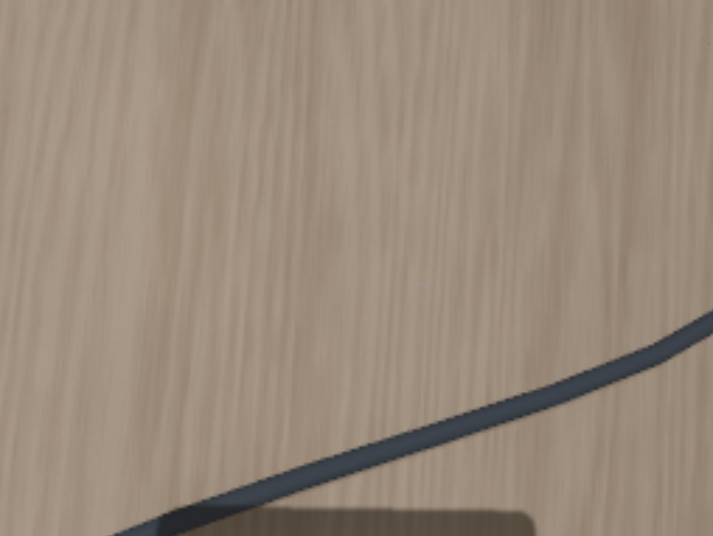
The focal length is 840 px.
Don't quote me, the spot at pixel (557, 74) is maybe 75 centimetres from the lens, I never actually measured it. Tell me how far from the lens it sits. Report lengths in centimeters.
20.6 centimetres
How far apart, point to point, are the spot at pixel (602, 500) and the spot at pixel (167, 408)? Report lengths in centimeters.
10 centimetres
